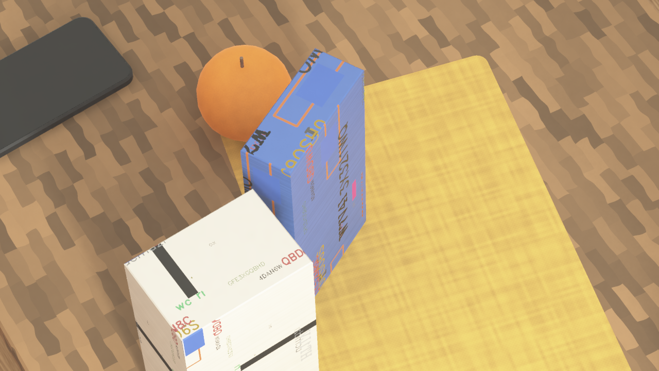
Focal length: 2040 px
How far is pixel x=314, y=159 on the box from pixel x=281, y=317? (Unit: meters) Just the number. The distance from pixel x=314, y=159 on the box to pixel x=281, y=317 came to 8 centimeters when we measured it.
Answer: 0.08
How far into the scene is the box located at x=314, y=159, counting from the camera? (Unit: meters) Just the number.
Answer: 1
